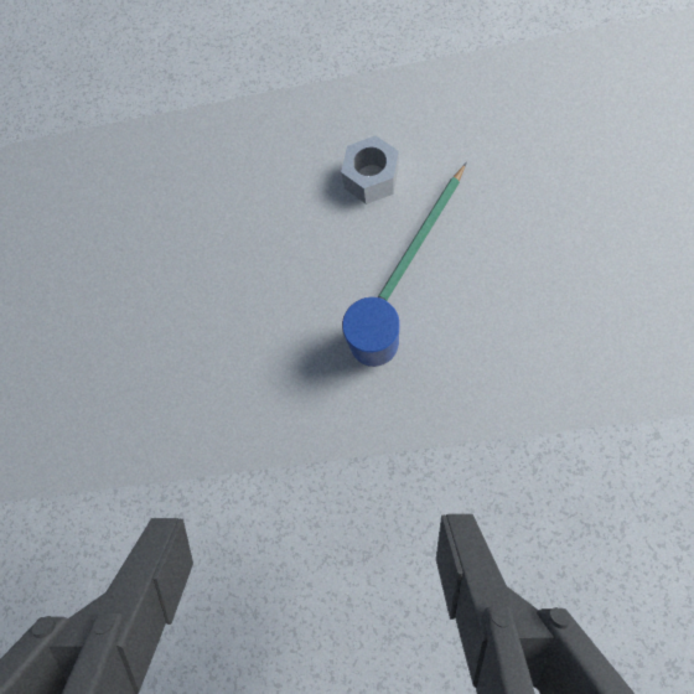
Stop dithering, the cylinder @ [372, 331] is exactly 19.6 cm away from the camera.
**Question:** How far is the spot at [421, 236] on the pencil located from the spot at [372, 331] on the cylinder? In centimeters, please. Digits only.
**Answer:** 7.8

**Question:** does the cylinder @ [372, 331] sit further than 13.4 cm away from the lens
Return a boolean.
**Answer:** True

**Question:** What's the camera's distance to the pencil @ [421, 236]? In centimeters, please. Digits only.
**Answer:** 23.9

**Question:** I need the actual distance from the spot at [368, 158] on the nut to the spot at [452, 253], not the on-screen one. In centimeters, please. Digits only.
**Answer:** 8

